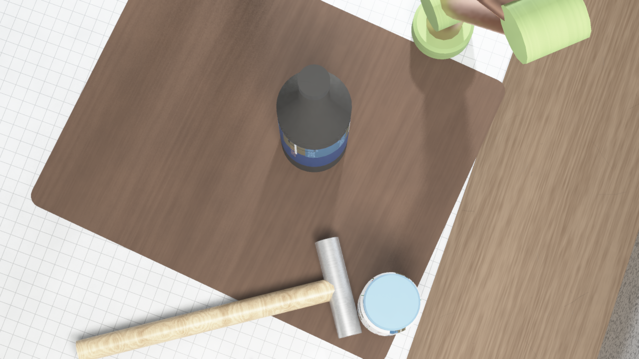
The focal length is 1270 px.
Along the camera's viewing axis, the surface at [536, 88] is 208.2 centimetres out.
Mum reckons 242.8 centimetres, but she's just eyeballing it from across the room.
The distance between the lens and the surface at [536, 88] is 208.2 centimetres.
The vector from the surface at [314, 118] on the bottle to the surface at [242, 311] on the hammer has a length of 27.9 centimetres.
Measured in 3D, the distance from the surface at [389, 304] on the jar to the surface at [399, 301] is 1.1 centimetres.
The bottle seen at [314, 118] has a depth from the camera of 123 centimetres.
